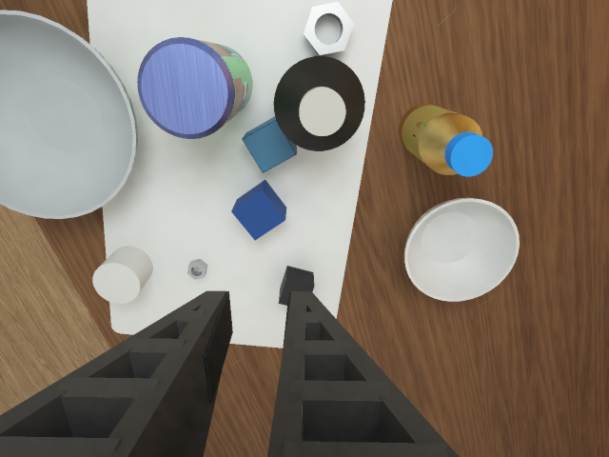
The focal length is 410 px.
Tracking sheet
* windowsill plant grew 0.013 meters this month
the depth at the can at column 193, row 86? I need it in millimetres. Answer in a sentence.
That's 272 mm.
